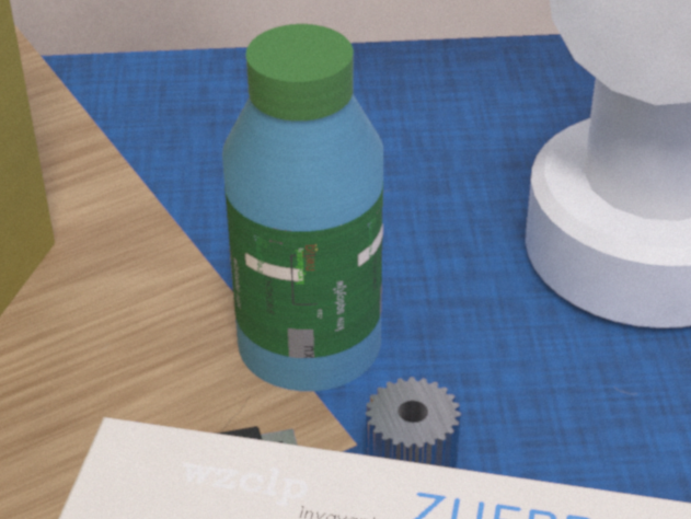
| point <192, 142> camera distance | 55.2 centimetres. |
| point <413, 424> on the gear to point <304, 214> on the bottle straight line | 6.9 centimetres. |
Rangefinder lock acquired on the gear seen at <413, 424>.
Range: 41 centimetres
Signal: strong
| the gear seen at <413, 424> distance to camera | 41 centimetres. |
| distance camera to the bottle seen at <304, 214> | 40.3 centimetres. |
